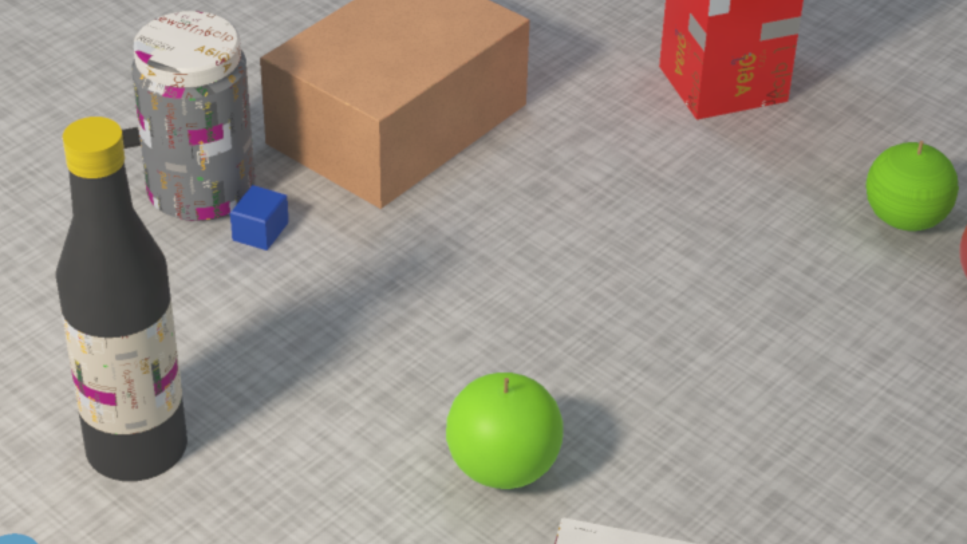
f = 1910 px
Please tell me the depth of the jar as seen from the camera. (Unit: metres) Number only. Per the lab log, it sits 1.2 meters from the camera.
1.2

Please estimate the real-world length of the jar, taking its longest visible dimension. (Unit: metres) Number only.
0.14

